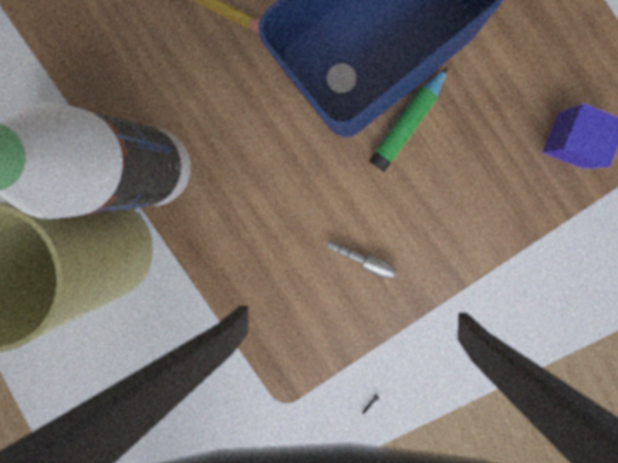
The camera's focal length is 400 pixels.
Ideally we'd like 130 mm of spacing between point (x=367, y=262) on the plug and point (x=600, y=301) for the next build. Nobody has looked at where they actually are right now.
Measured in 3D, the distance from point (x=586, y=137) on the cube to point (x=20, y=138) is 311 mm.
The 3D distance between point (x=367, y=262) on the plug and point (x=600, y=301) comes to 176 mm.
